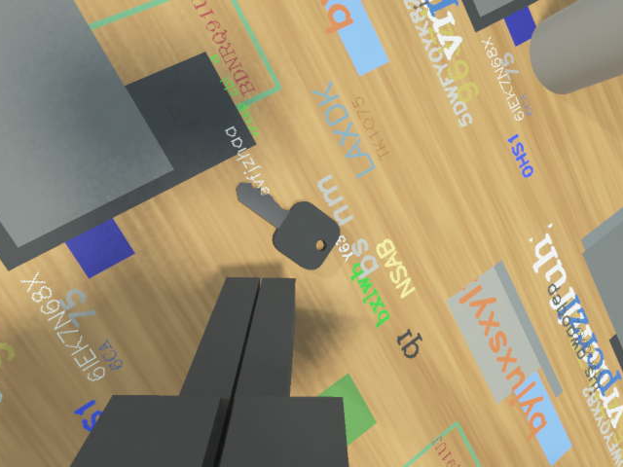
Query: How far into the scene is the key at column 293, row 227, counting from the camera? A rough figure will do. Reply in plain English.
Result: About 15 centimeters from the camera.
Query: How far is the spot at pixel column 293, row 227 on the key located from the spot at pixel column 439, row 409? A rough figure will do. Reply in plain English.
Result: The distance is about 10 centimeters.
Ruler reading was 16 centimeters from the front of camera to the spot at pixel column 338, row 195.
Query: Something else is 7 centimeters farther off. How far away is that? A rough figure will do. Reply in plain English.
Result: That would be 23 centimeters.
